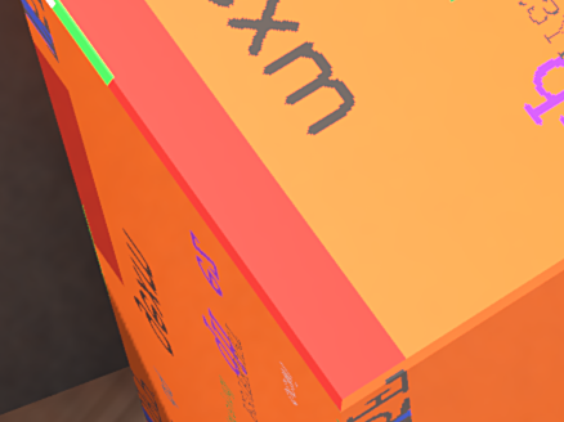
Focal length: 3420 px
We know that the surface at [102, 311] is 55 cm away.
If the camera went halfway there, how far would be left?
27.5 cm
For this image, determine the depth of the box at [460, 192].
36.8 cm
